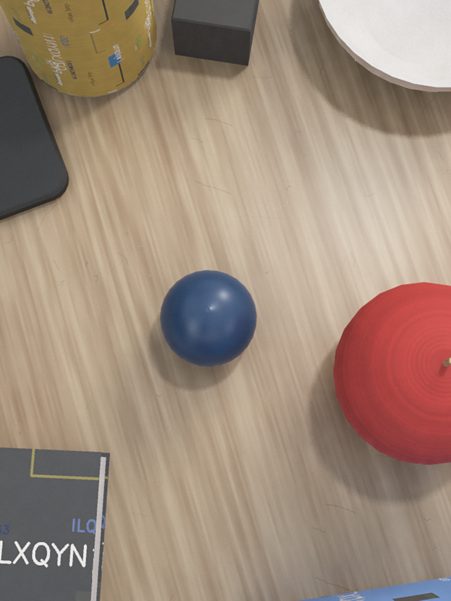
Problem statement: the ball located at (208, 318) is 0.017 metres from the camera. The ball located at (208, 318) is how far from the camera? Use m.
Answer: I think there's been a mix-up: it looks like 0.369 metres, not 0.017 metres.
